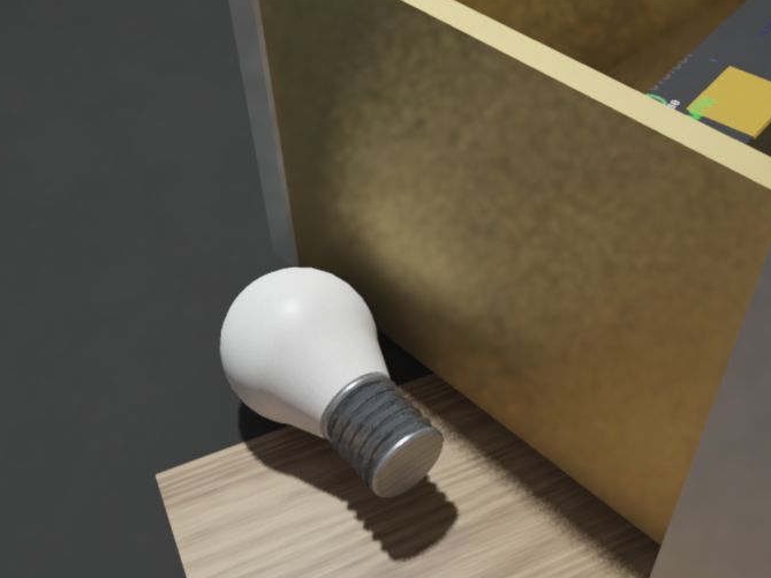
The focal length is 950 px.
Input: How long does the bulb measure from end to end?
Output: 3 inches or so.
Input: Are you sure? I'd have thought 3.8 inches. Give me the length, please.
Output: Roughly 3 inches.
